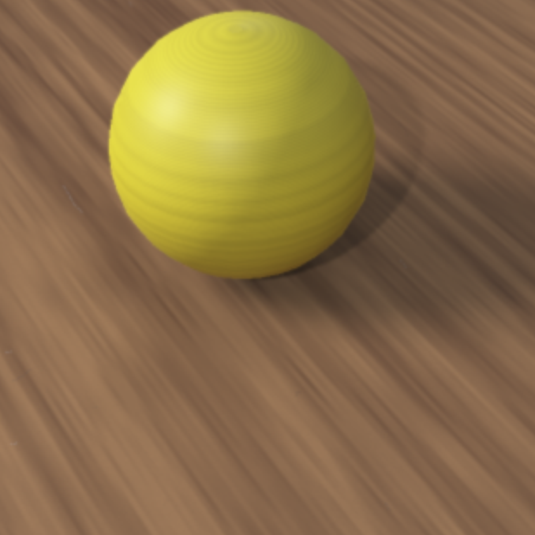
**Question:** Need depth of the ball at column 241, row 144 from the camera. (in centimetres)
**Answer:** 33.2 centimetres

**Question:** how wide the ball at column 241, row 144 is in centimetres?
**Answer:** 6.3 centimetres

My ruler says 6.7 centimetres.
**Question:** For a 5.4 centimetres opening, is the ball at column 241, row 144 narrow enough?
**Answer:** no

